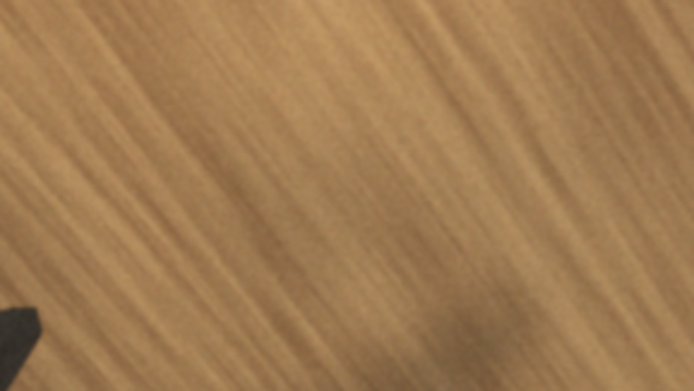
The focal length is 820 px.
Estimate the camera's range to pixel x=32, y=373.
182 mm.
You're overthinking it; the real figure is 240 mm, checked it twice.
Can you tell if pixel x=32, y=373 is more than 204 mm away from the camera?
Yes.
